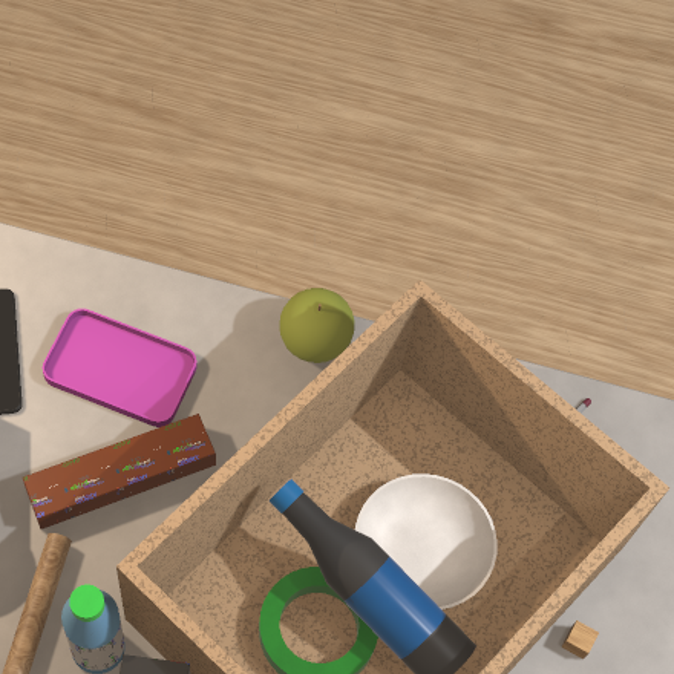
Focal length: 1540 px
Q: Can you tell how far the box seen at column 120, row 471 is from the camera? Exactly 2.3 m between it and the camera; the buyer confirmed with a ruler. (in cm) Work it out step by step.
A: Depth ≈ 230.0 cm (as stated)
There's nothing to calculate: the depth is 230.0 cm.
